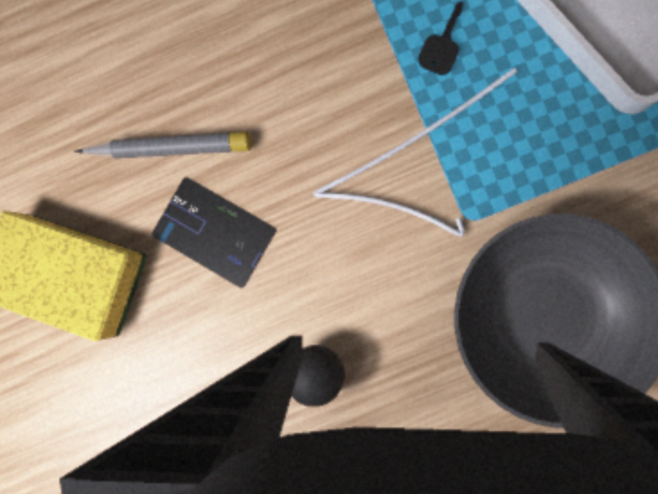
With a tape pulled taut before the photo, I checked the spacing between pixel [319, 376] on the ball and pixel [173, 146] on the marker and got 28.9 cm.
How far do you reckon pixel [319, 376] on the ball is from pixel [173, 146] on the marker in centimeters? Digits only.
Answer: 28.9
